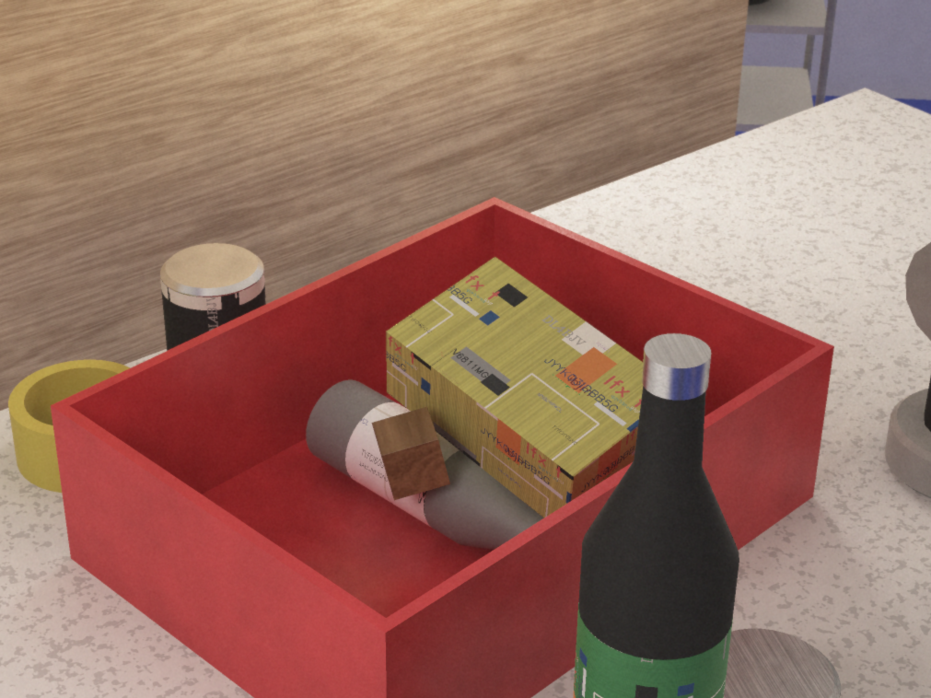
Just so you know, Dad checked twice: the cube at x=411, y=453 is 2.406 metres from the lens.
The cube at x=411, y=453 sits 2.406 metres from the camera.
